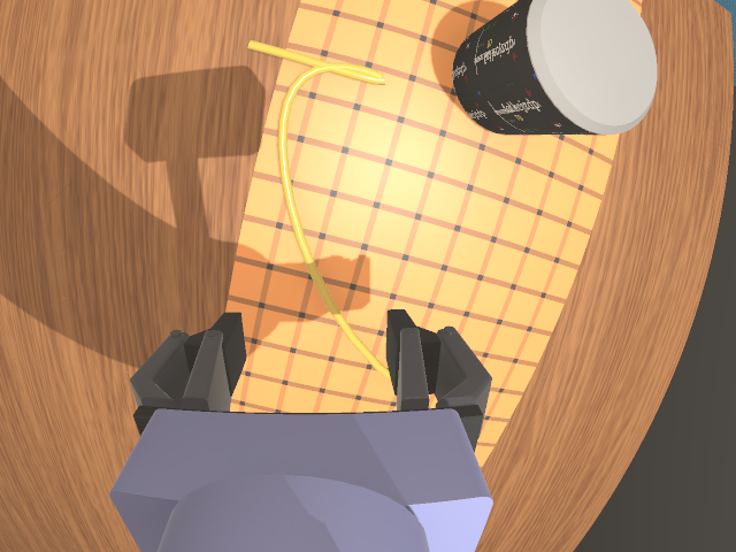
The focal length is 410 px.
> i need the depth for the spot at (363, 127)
The scene depth at the spot at (363, 127) is 238 millimeters.
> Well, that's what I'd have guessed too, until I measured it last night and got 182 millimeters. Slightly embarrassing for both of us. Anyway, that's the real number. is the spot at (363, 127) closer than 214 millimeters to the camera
yep
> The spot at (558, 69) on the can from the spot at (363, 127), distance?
The Euclidean distance from the spot at (558, 69) on the can to the spot at (363, 127) measures 100 millimeters.
